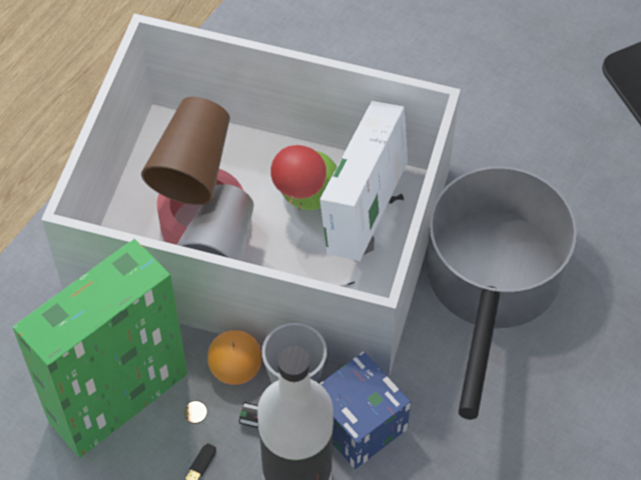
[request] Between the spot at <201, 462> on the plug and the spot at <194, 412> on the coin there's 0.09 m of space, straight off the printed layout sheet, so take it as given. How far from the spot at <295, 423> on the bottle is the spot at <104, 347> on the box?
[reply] 0.3 m
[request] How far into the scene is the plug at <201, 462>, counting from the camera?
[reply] 2.33 m
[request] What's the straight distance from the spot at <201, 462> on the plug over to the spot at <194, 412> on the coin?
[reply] 0.09 m
